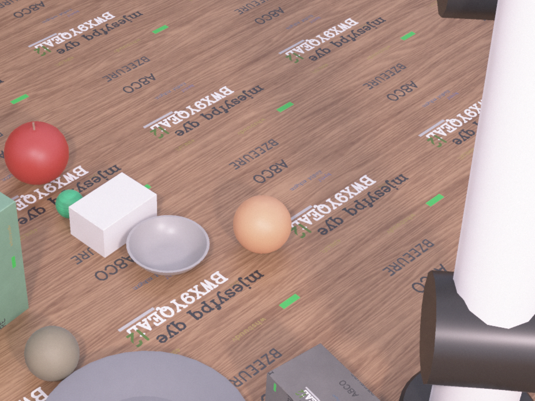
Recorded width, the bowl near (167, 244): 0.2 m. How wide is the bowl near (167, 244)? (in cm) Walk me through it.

Actual size = 20.0 cm (from the question)
No estimate is needed, so the answer is 20.0 cm.
